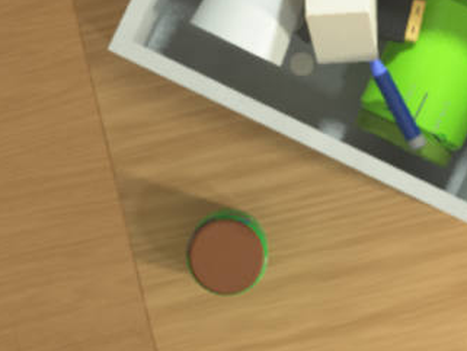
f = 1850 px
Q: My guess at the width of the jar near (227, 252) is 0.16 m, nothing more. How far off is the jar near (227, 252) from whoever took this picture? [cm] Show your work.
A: Physical span ≈ 6.0 cm
Edge pixels: (186, 251), (266, 251)
Span in pixels = 266 - 186 = 80 px
Distance = focal length × physical span / span in pixels = 1850 × 6.0 / 80 = 138.8 cm
